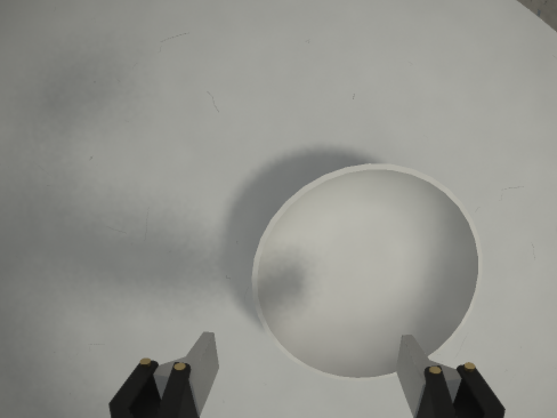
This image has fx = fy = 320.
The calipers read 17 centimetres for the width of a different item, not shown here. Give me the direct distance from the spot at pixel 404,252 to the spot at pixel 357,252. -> 3.2 centimetres.
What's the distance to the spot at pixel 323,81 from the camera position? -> 18.9 centimetres.
